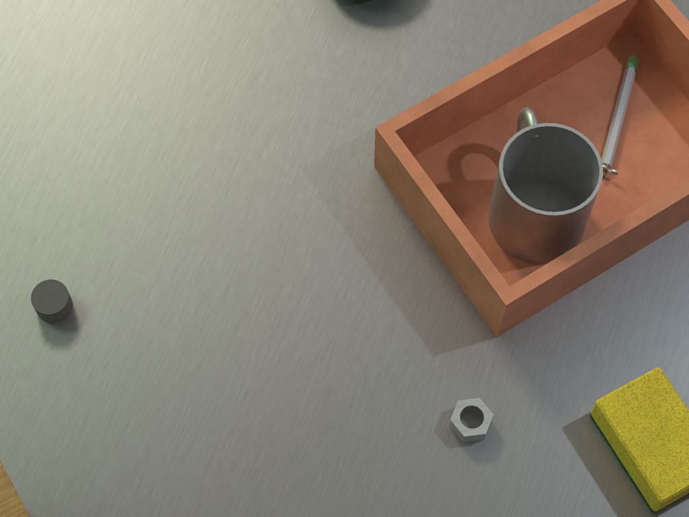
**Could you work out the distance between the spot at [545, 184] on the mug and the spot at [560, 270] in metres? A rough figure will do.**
0.13 m

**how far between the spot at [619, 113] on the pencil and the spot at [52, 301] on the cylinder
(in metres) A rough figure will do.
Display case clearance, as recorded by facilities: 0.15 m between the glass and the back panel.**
0.55 m

